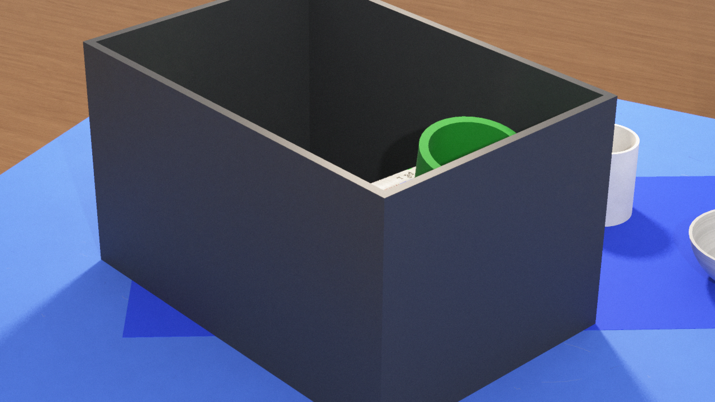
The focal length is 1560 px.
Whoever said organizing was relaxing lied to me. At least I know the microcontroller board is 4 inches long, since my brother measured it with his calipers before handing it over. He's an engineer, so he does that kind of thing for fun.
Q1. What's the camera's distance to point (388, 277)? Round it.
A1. About 45 inches from the camera.

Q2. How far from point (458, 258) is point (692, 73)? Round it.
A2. 106 inches or so.

